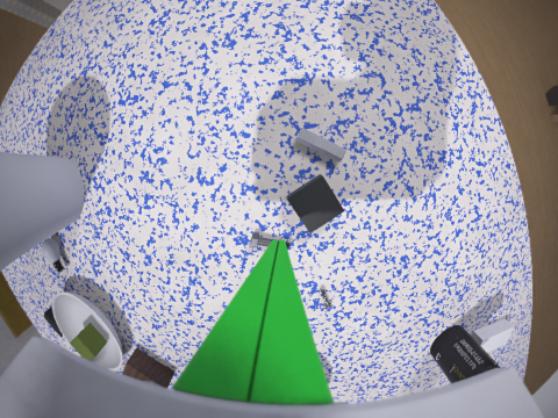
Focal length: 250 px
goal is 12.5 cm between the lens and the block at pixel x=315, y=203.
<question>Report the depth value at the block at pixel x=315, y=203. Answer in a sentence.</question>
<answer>It's about 15.6 cm away.</answer>
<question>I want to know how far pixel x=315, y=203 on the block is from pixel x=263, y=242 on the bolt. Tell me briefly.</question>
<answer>4.5 cm</answer>
